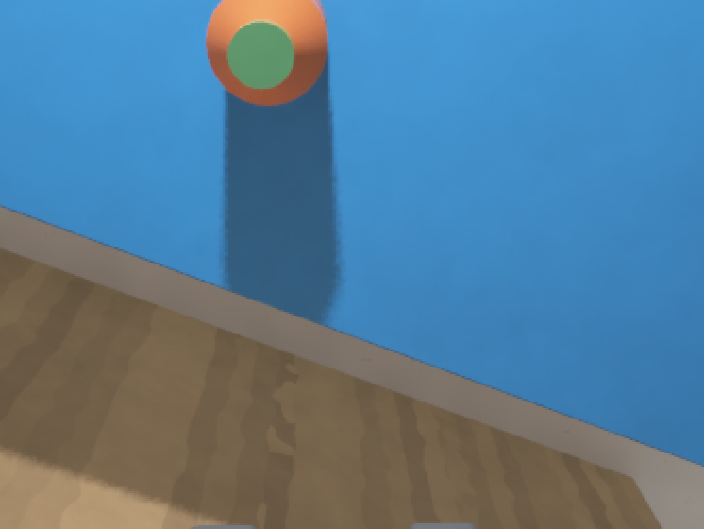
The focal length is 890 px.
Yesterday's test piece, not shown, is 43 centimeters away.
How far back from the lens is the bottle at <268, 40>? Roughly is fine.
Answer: ~39 centimeters
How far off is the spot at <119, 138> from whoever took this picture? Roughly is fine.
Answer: ~56 centimeters
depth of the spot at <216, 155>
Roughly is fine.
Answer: ~56 centimeters
